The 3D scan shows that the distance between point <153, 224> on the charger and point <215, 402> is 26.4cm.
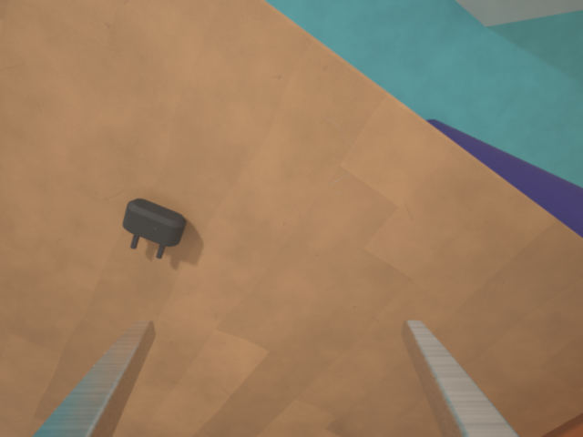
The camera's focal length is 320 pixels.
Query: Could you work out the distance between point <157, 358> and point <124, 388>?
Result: 27cm.
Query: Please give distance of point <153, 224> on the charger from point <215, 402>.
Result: 26.4cm.
